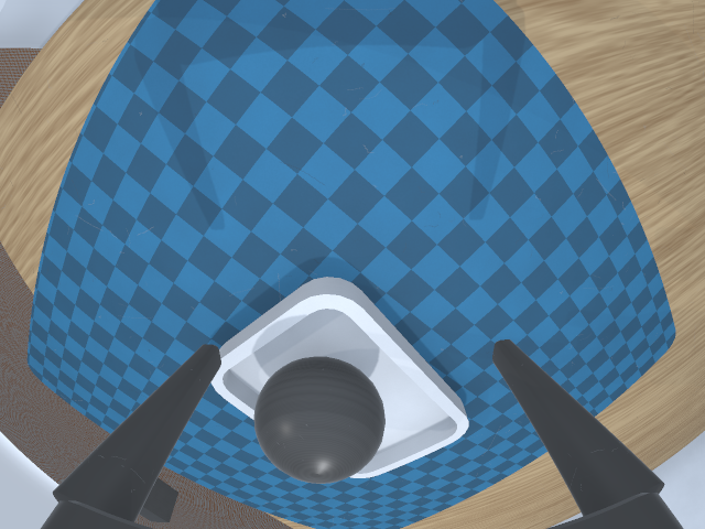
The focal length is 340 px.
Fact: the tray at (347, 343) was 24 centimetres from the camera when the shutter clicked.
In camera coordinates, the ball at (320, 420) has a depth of 17 centimetres.
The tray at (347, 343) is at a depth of 24 centimetres.
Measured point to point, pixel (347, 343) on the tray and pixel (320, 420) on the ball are 7 centimetres apart.
